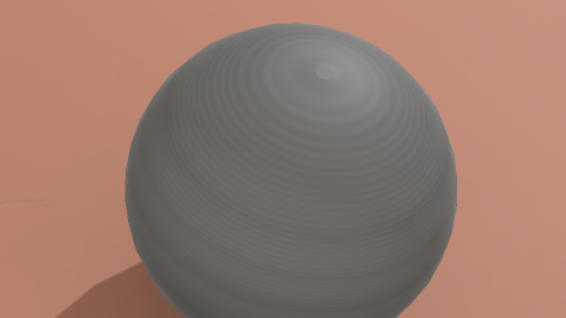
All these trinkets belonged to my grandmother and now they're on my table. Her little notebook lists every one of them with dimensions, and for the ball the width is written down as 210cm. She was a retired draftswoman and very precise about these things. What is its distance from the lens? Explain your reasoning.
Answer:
210cm can't be right, so I'll go by the picture.
True span ≈ 4.1 cm
Edges: (173, 306), (407, 71)
Span in the image = √((407 − 173)² + (306 − 71)²) = 332 px
Focal length ≈ 2250 px
Distance from the camera = focal length × true span ÷ span in the image = 2250 × 4.1 ÷ 332 = 27.8 cm
